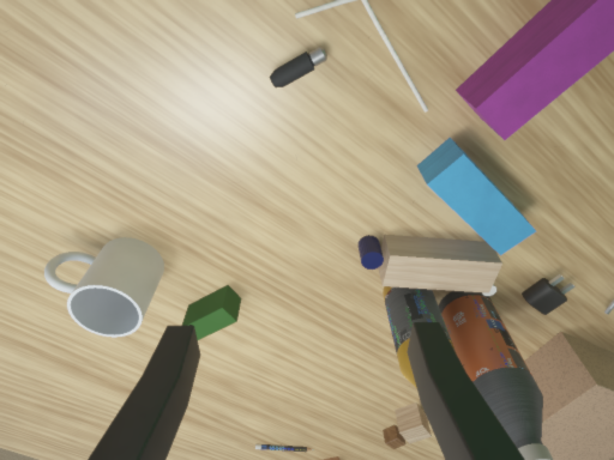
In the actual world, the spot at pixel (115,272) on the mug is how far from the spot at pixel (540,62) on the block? Approximately 41.8 cm.
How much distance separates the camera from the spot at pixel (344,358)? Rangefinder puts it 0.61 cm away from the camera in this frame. That 0.61 cm doesn't fit this picture. I'd estimate 57.9 cm.
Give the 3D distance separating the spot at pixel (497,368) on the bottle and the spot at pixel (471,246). Approximately 13 cm.
